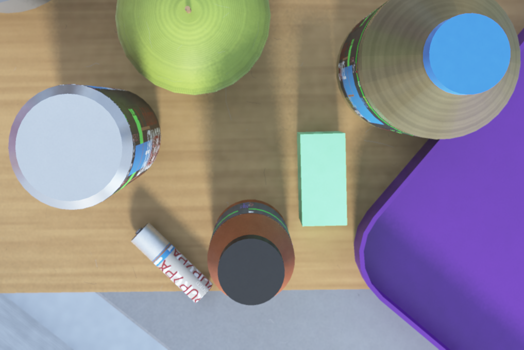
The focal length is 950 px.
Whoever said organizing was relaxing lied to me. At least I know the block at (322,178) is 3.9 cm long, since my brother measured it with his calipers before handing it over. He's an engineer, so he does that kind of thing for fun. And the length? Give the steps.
Actual size = 3.9 cm (given)
No estimate is needed, so the answer is 3.9 cm.
